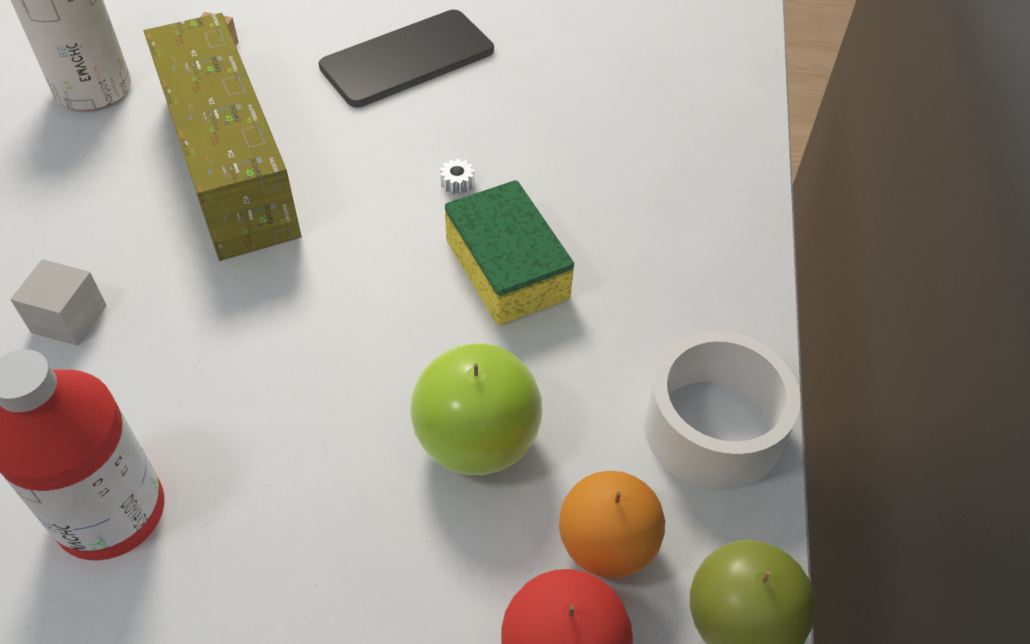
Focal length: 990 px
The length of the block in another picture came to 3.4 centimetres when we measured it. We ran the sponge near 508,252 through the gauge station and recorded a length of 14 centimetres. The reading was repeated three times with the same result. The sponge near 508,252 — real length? 14 centimetres end to end.
